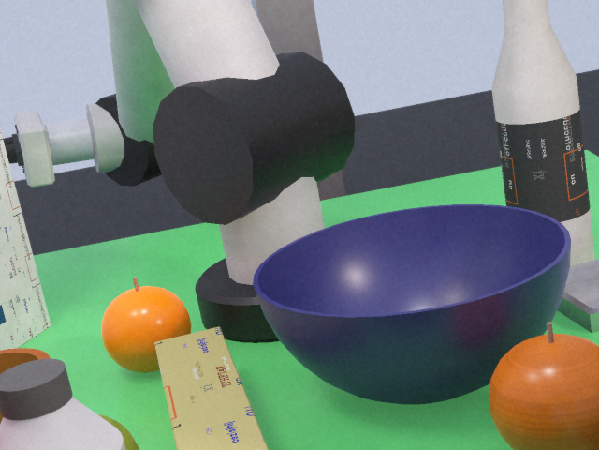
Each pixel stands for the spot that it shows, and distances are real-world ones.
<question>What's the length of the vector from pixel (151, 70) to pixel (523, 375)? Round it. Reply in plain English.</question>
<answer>The Euclidean distance from pixel (151, 70) to pixel (523, 375) measures 0.53m.</answer>
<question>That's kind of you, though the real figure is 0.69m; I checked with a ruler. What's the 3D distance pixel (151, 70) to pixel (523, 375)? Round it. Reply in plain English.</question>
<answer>As the crow flies, pixel (151, 70) to pixel (523, 375) is 0.69m.</answer>
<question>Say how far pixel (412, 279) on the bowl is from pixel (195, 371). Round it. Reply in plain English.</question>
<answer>Taking depth into account, pixel (412, 279) on the bowl and pixel (195, 371) are 0.23m apart.</answer>
